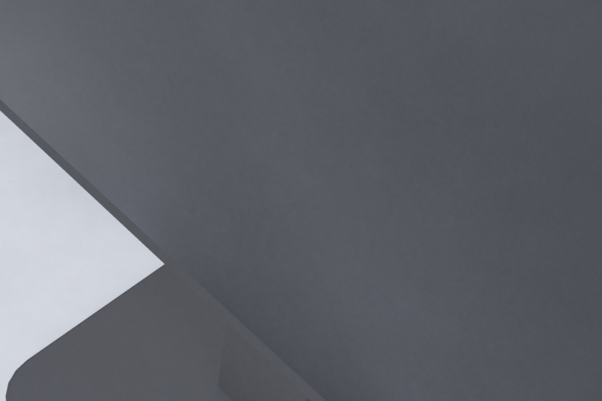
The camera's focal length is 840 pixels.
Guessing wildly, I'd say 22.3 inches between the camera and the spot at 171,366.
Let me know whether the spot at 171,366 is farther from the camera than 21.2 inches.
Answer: no
